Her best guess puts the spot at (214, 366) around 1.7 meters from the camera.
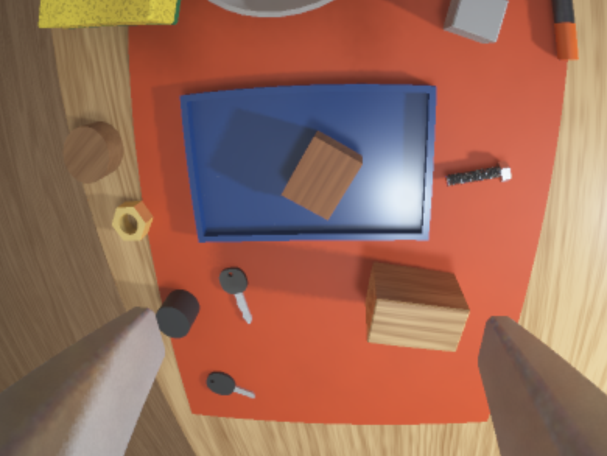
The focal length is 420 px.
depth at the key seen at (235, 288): 0.31 meters
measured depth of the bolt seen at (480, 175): 0.252 meters
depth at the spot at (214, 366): 0.347 meters
